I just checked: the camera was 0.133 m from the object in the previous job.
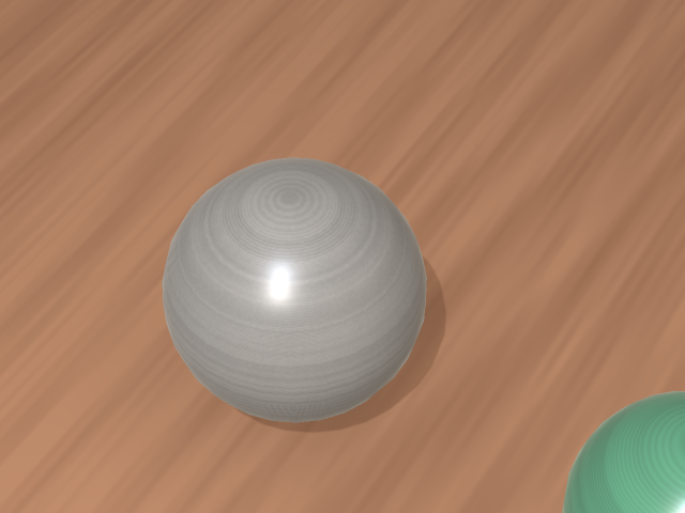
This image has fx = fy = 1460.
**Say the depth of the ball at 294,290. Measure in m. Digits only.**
0.336

